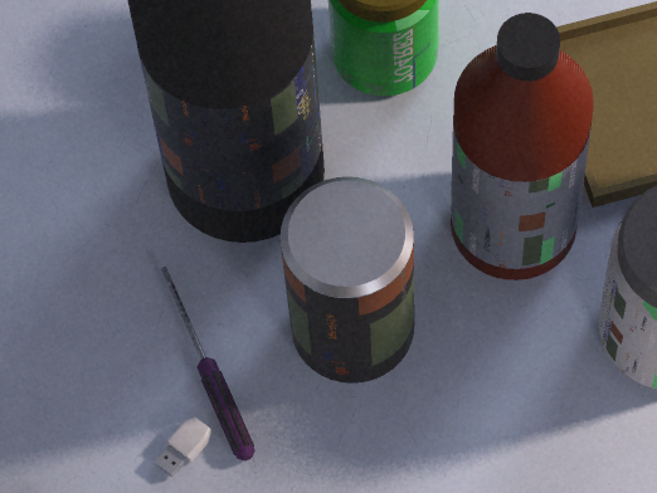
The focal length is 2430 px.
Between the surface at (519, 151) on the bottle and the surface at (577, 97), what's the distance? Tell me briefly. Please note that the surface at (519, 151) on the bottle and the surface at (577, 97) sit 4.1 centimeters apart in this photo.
4.1 centimeters

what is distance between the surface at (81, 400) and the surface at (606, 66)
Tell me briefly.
Straight line: 36.8 centimeters.

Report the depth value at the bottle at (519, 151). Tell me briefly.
125.2 centimeters from the camera.

